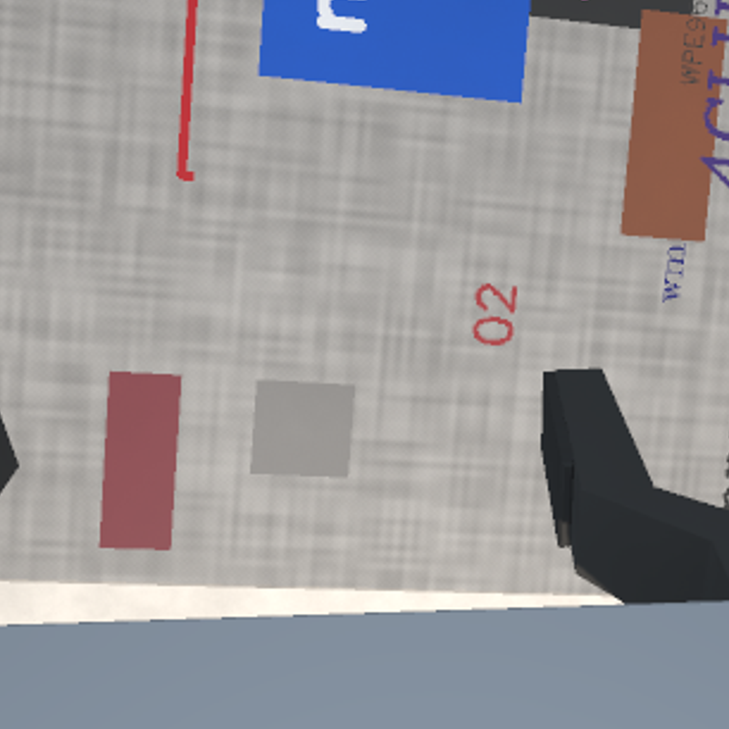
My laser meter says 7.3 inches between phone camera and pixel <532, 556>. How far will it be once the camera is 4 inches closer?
Going by the figure you gave, it's 3.3 inches.
